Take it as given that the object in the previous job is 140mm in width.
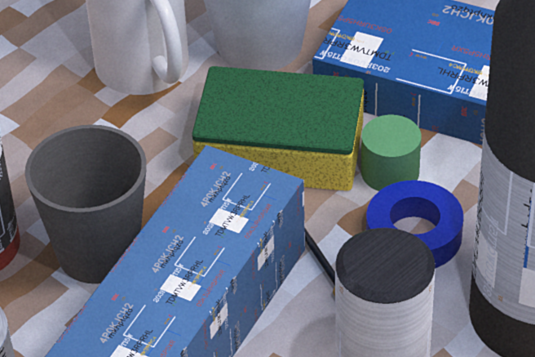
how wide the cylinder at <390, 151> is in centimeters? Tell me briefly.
The span of the cylinder at <390, 151> from edge to edge is 3.8 cm.
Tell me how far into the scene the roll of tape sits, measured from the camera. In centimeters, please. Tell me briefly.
The camera is separated from the roll of tape by 113.7 cm.
